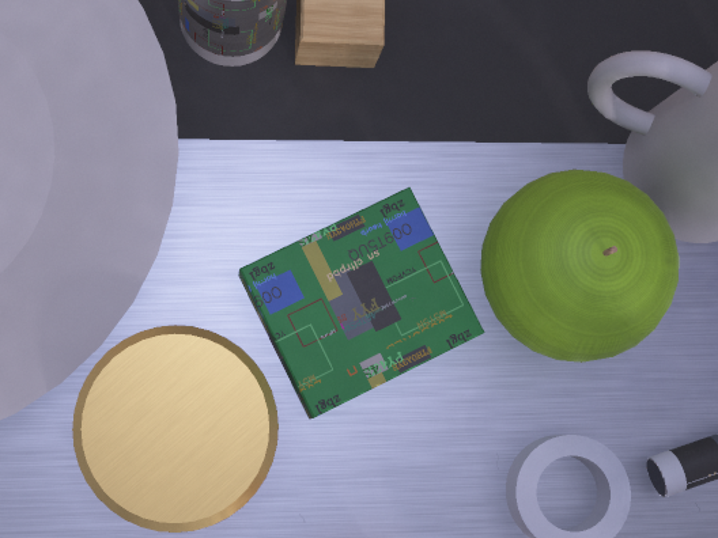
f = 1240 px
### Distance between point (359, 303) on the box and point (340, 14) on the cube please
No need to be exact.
roughly 13cm

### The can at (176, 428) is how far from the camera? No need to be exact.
Around 50cm.

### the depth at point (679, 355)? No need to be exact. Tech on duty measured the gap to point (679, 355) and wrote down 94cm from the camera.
Using the given value, 94cm.

